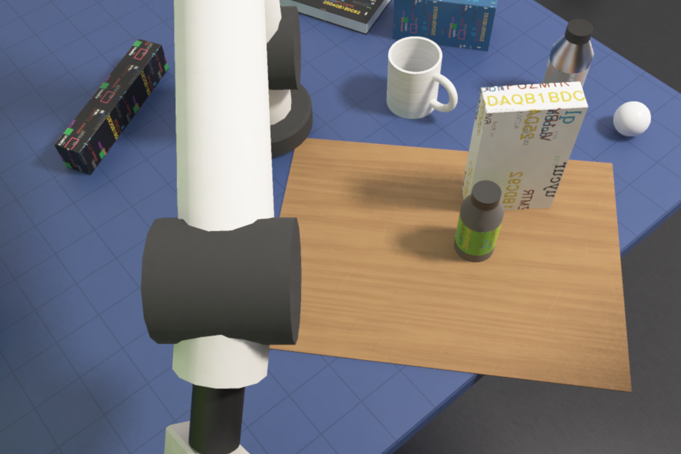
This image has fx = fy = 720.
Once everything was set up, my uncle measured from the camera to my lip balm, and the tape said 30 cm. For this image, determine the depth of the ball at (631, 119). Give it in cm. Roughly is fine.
The ball at (631, 119) sits about 89 cm away.
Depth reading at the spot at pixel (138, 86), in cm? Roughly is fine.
The depth is 95 cm.
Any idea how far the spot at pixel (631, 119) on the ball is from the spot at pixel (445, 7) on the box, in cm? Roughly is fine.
That's roughly 28 cm.
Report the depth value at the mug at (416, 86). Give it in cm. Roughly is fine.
Looks like 90 cm.
